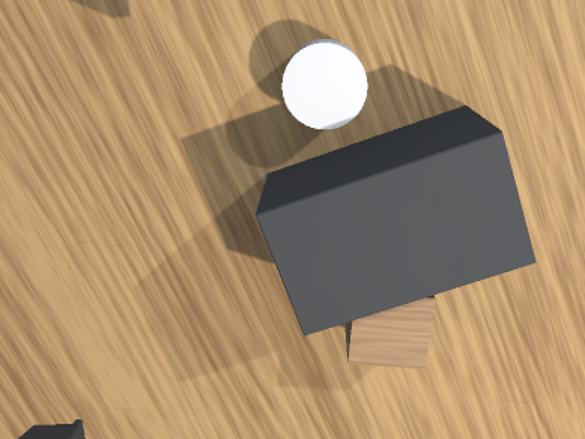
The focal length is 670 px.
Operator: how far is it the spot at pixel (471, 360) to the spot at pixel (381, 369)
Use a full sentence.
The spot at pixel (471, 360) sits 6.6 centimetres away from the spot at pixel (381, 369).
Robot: In the real scene, the spot at pixel (471, 360) and the spot at pixel (381, 369) are separated by 6.6 centimetres, point to point.
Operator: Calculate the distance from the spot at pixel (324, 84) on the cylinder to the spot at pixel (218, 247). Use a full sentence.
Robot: In the real scene, the spot at pixel (324, 84) on the cylinder and the spot at pixel (218, 247) are separated by 13.9 centimetres, point to point.
